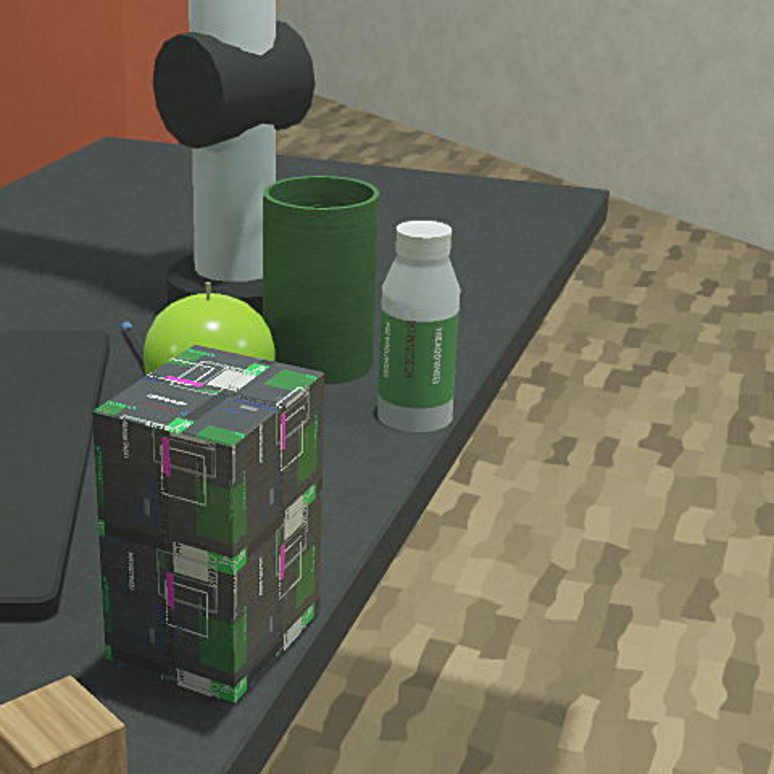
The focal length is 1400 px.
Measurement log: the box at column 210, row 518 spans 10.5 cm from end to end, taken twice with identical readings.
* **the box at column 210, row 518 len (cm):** 10.5
